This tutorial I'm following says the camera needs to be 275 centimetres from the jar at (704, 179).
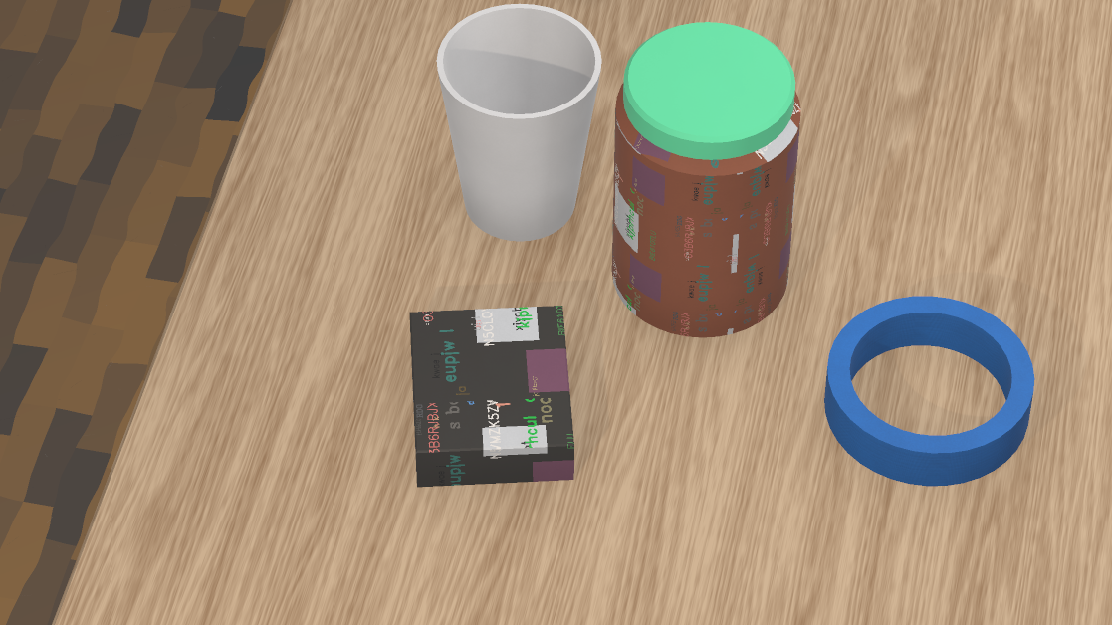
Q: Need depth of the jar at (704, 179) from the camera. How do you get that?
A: Physical span ≈ 15.3 cm
Opposite edges: (692, 337), (714, 23)
Apparent span = √((714 - 692)² + (337 - 23)²) = 315 px
Focal length ≈ 3510 px
Distance from the camera = focal length × physical span / apparent span = 3510 × 15.3 / 315 = 170.5 cm
